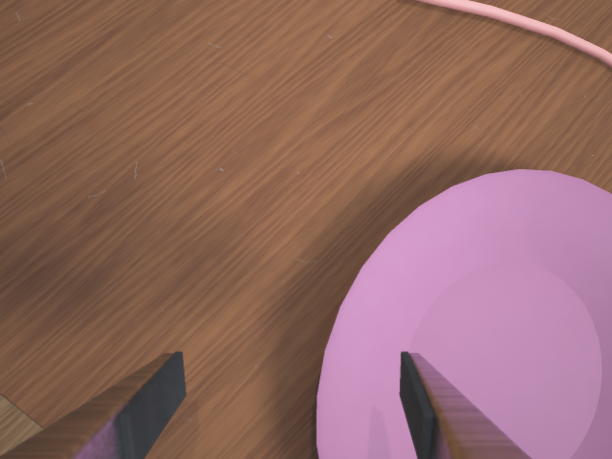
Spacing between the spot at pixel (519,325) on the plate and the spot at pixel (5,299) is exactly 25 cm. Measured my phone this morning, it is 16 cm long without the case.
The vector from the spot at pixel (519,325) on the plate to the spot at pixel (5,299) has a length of 25 cm.
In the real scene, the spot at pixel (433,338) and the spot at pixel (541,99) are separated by 15.8 cm, point to point.
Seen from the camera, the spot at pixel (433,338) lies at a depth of 16.9 cm.
